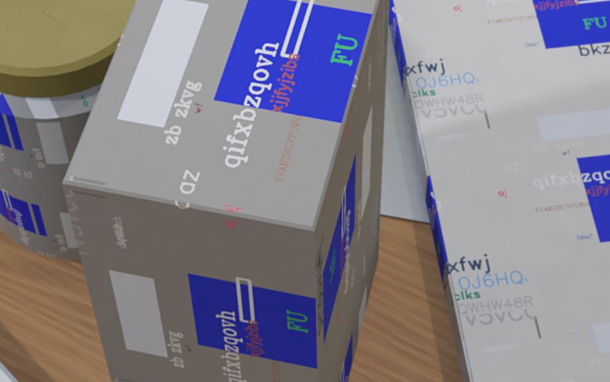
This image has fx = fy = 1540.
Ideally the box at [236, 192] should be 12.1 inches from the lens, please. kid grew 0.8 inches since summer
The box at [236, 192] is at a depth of 16 inches.
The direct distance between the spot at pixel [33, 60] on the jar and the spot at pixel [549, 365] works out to 8.1 inches.
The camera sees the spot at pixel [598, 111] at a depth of 23.8 inches.
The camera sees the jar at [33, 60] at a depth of 19.7 inches.
